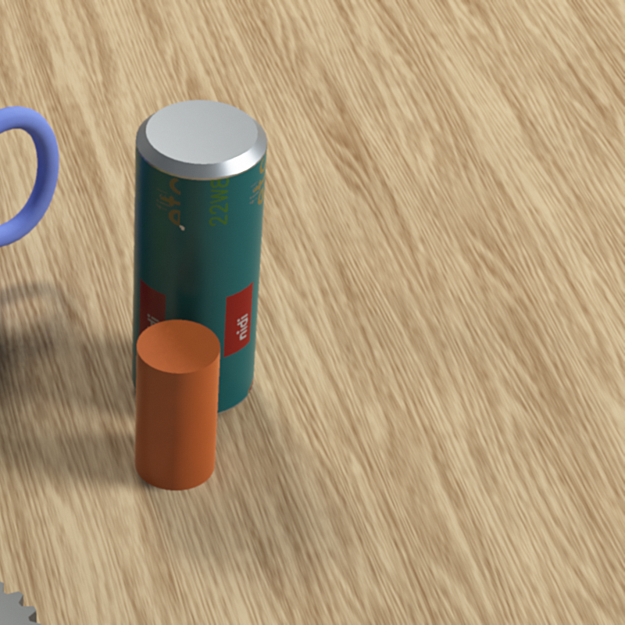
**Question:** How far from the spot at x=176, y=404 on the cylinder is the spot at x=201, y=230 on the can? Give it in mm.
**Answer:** 70 millimetres

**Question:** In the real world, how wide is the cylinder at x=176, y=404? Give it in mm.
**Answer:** 33 millimetres

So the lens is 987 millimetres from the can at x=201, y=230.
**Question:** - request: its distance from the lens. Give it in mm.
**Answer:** 987 millimetres

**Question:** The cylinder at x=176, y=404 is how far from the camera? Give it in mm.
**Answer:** 990 millimetres

